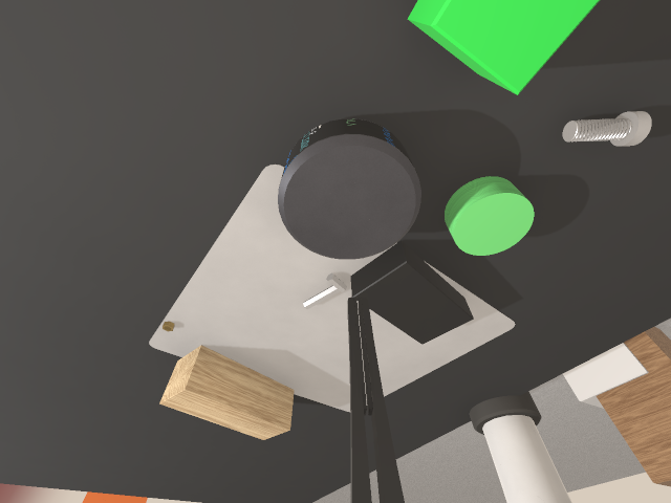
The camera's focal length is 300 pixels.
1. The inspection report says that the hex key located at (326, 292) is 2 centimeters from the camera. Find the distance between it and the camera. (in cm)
2 centimeters can't be right. It looks like about 26.7 centimeters.
